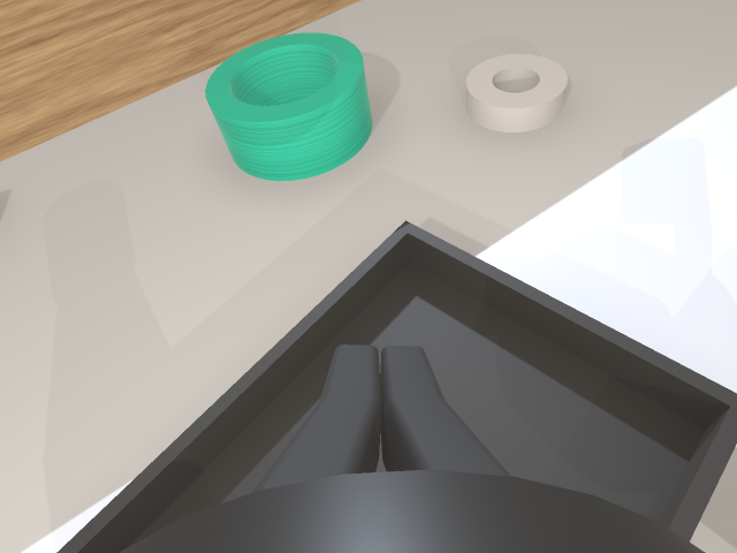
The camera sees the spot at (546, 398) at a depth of 22.2 cm.
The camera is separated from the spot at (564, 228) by 28.4 cm.
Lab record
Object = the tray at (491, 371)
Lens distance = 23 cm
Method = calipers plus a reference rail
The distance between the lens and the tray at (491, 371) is 23 cm.
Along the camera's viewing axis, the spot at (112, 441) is 23.8 cm out.
